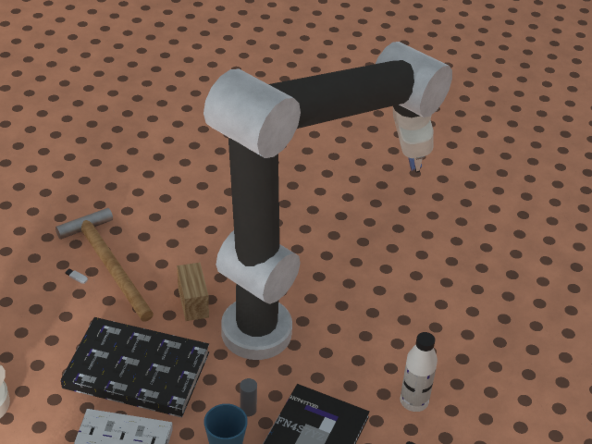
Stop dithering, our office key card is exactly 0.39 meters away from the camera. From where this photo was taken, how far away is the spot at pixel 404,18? 2.73 meters
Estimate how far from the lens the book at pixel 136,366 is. 1.86 meters
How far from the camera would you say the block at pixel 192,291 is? 1.94 meters
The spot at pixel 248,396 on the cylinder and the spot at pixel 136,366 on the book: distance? 0.21 meters
